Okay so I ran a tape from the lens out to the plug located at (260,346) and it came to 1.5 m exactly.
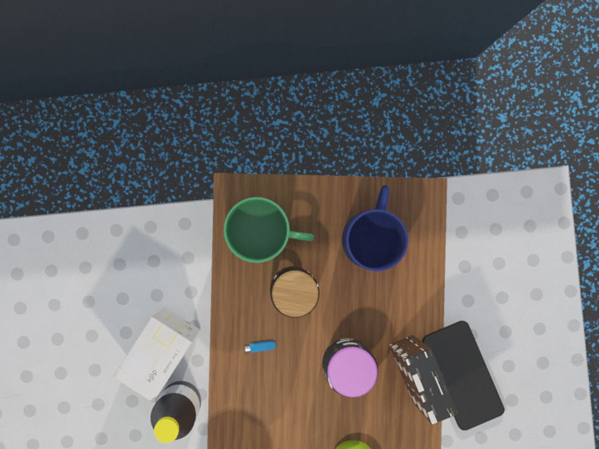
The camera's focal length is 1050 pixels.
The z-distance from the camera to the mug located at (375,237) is 1.5 m.
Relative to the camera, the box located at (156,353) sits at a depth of 1.3 m.
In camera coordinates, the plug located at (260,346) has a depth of 1.5 m.
